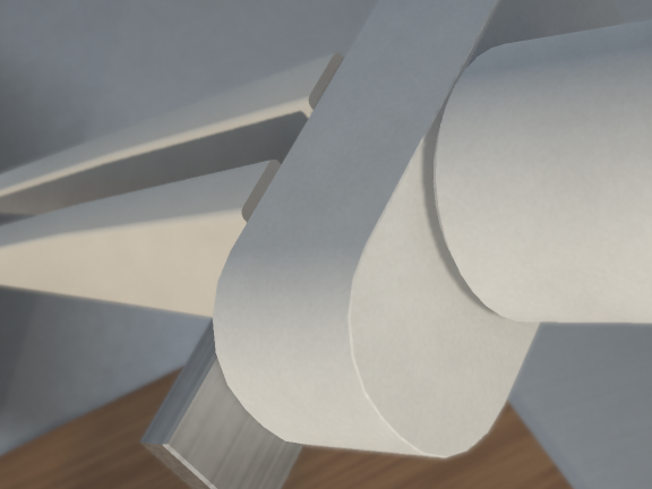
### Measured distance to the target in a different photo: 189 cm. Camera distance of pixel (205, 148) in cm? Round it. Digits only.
25

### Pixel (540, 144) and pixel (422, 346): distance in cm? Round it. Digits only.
3

